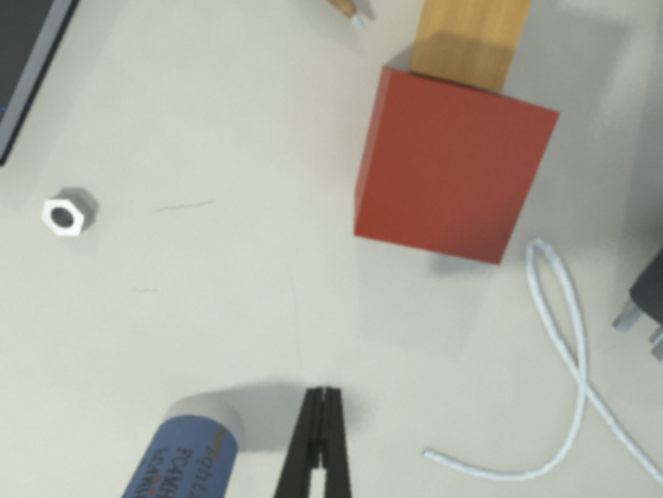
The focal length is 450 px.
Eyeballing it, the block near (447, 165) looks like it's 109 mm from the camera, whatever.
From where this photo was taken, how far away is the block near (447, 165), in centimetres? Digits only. 13.9
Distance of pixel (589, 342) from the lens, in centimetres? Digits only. 22.3
